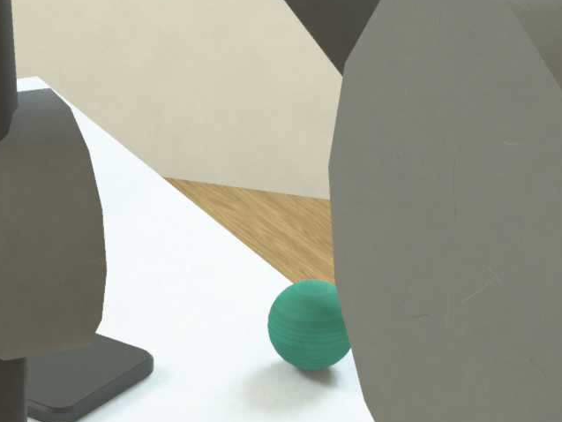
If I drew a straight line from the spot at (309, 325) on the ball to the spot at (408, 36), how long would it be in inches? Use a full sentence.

The segment joining the spot at (309, 325) on the ball and the spot at (408, 36) has a length of 26.2 inches.

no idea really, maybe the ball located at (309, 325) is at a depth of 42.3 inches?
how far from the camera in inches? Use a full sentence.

Relative to the camera, the ball located at (309, 325) sits at a depth of 39.9 inches.

